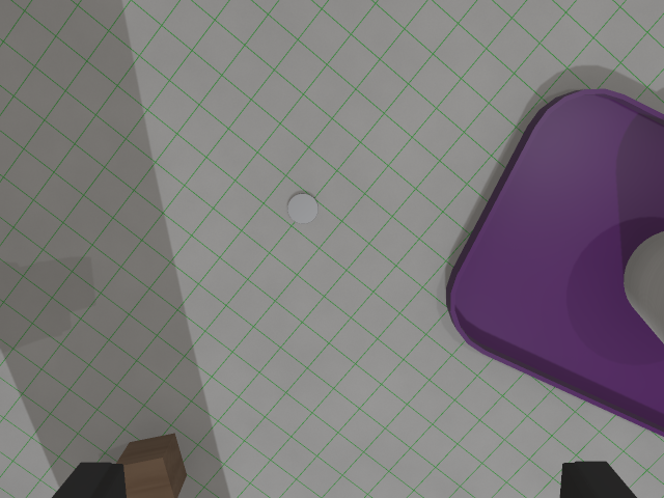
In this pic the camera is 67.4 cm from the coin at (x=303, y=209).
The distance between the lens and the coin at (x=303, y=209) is 67.4 cm.
